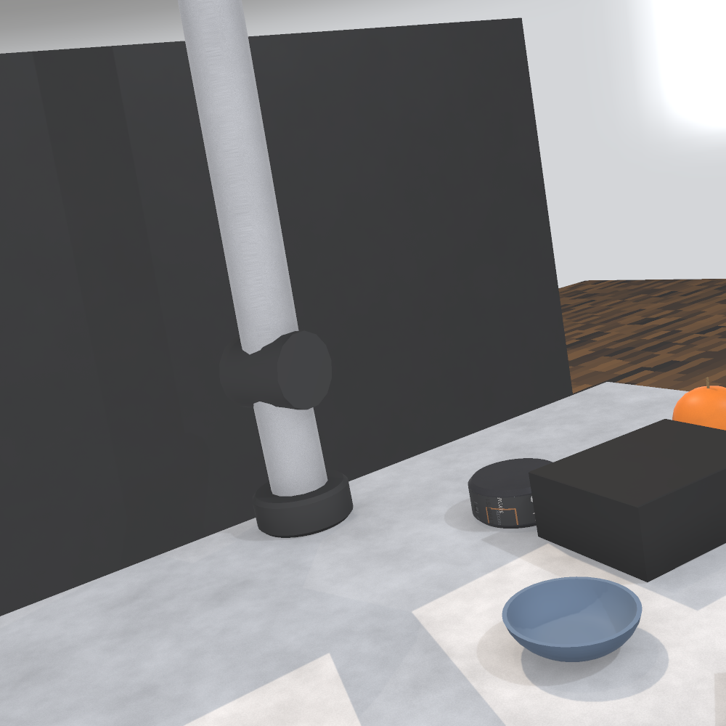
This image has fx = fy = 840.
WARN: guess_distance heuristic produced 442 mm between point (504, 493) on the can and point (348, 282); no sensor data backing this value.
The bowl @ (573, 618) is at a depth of 553 mm.
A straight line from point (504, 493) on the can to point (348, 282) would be 367 mm long.
